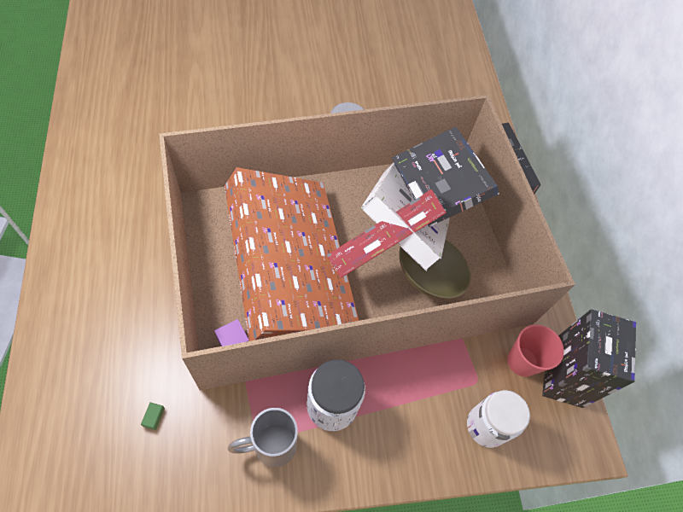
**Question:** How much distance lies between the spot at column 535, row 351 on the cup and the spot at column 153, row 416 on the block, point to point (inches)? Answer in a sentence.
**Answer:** Measured in 3D, the distance from the spot at column 535, row 351 on the cup to the spot at column 153, row 416 on the block is 25.5 inches.

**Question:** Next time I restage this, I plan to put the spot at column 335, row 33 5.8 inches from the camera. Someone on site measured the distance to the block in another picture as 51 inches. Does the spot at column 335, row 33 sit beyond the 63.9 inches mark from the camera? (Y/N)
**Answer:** N

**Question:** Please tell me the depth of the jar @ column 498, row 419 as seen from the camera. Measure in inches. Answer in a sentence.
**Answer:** The camera sees the jar @ column 498, row 419 at a depth of 32.5 inches.

